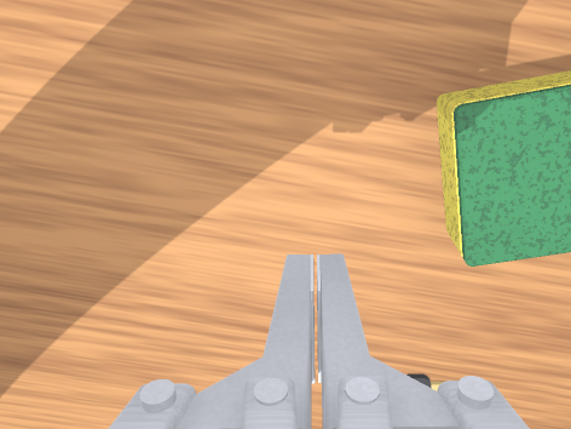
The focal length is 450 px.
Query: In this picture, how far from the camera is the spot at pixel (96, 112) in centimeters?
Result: 22.2
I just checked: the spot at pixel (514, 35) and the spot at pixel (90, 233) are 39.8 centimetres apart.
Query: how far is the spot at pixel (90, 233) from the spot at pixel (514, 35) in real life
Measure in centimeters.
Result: 39.8
